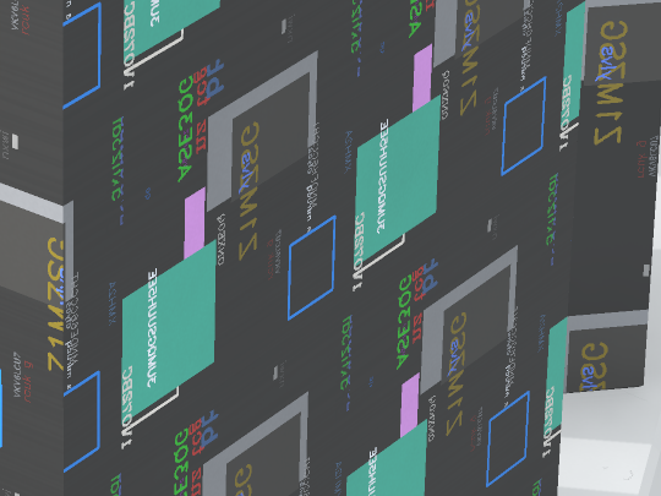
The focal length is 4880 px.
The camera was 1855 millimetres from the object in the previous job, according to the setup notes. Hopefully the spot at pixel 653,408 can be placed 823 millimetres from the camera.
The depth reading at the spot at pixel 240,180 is 906 millimetres.
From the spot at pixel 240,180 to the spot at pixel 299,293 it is 39 millimetres.
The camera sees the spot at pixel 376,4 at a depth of 928 millimetres.
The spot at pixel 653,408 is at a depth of 1118 millimetres.
